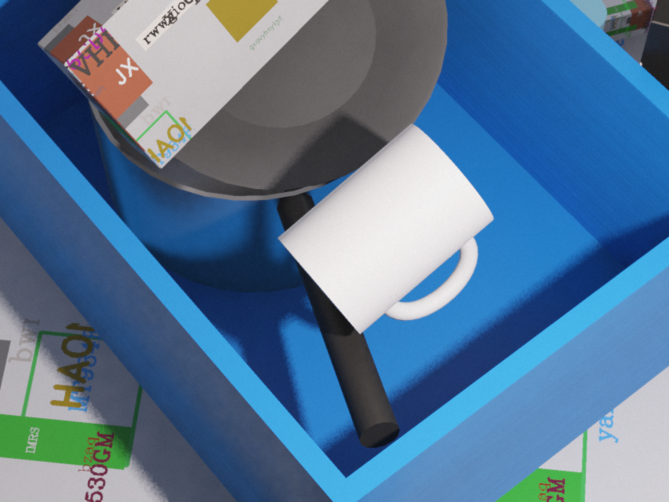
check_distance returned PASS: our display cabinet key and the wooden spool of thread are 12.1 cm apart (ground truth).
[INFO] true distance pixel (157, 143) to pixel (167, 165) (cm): 15.8
